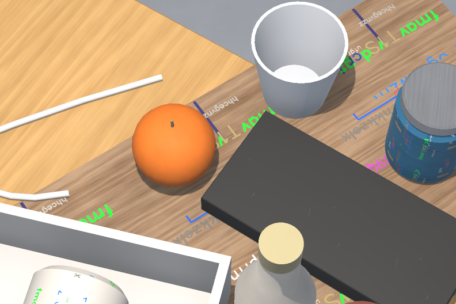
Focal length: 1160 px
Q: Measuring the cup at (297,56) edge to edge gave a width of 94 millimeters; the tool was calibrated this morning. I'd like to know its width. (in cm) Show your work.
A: Physical size ≈ 9.4 cm (given)
There's nothing to calculate: the width is 9.4 cm.
